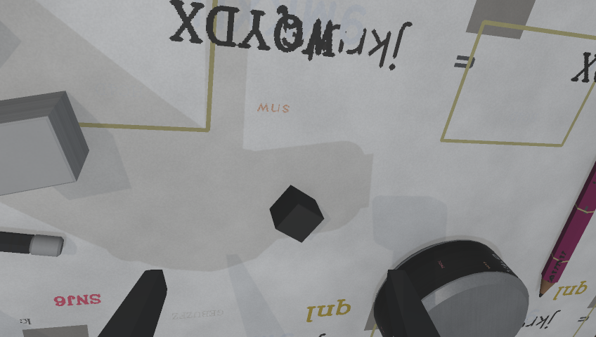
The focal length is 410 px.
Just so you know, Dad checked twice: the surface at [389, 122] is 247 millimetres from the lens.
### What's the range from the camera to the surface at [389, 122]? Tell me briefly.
247 millimetres, as you mentioned.

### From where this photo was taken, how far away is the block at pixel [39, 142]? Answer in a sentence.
The camera is 172 millimetres from the block at pixel [39, 142].

